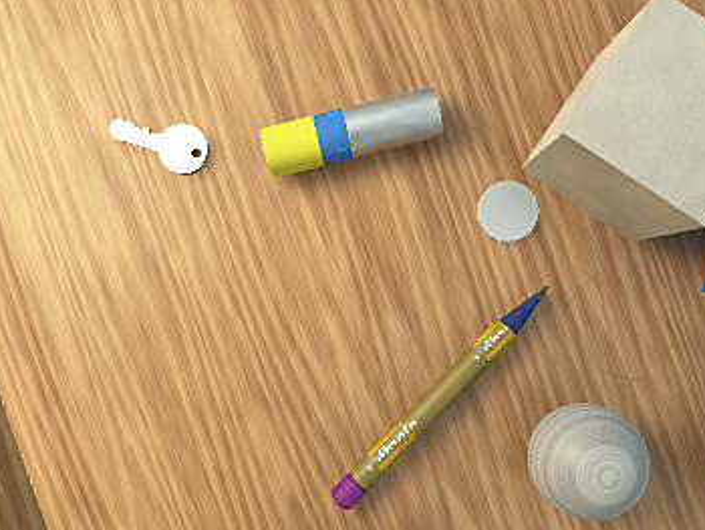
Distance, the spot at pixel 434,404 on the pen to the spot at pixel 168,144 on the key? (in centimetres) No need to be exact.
14 cm

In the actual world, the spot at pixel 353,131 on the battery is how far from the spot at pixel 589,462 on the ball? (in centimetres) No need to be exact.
14 cm

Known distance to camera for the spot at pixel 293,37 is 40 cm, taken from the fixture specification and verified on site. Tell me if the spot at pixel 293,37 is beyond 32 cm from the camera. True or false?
True

